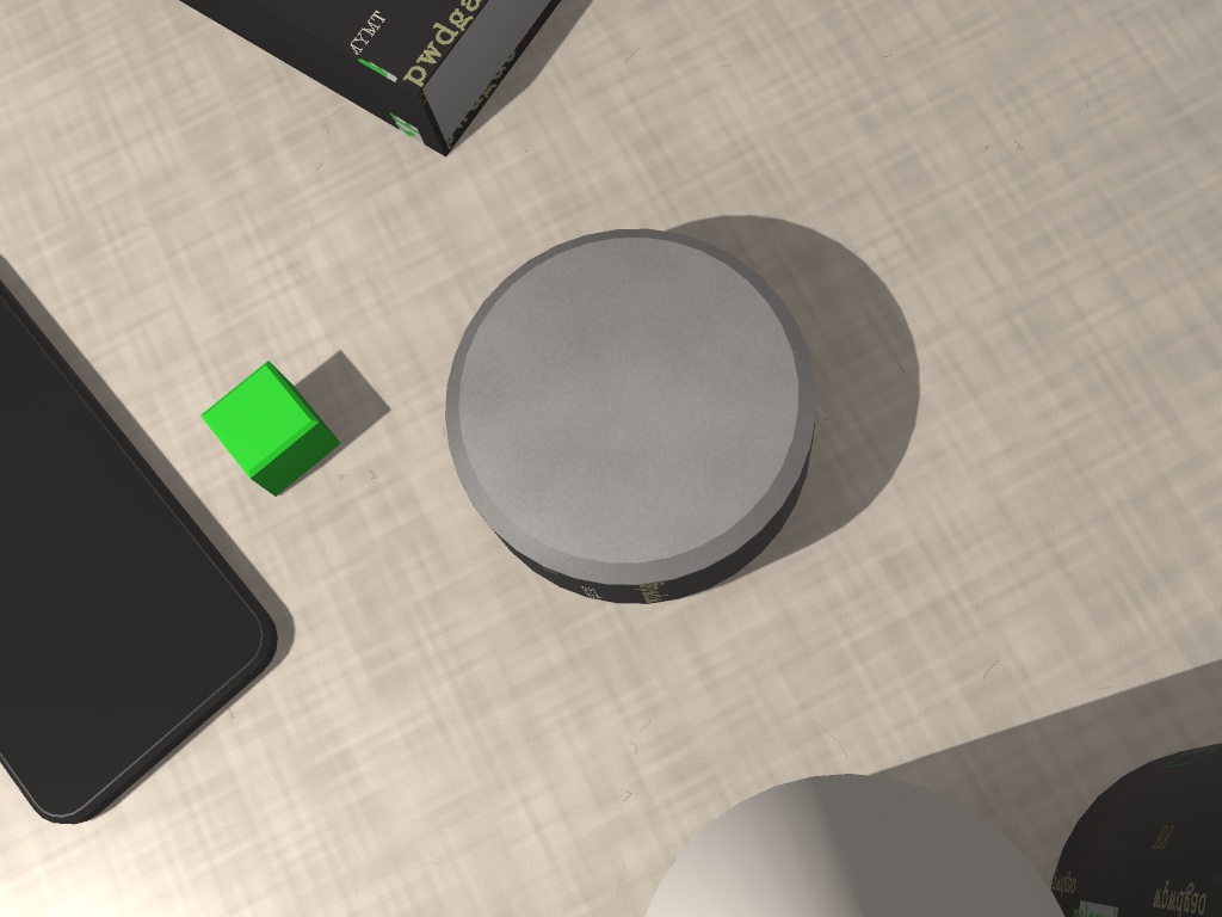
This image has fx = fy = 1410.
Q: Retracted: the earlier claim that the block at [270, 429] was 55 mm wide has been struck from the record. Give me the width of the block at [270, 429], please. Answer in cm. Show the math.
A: Distance from the camera ≈ 34.0 cm
Edge pixels: (235, 458), (305, 400)
Size in the image = √((305 − 235)² + (458 − 400)²) = 91 px
Actual size = distance from the camera × size in the image / focal length = 34.0 × 91 / 1410 = 2.2 cm
